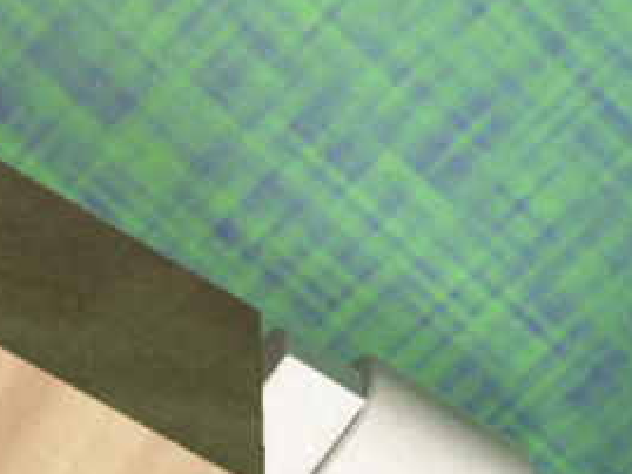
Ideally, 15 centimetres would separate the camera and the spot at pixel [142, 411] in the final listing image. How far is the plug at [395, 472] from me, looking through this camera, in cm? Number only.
19.7
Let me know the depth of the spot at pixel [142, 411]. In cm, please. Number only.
16.1
